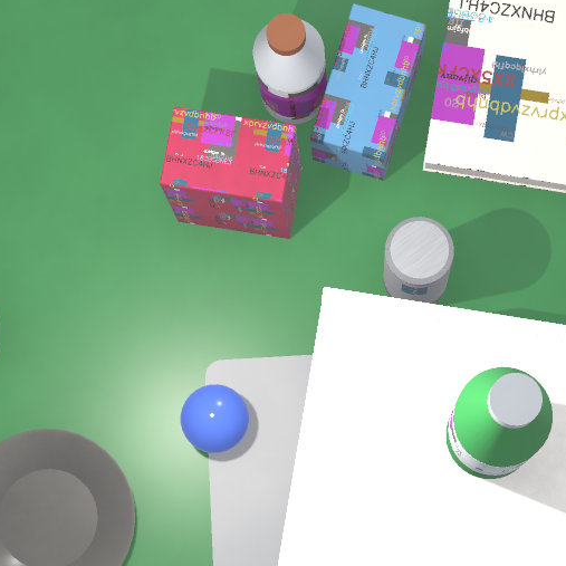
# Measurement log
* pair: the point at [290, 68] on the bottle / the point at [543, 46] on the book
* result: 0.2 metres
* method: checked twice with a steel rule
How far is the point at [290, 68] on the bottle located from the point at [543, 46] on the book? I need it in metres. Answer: I get 0.2 metres.
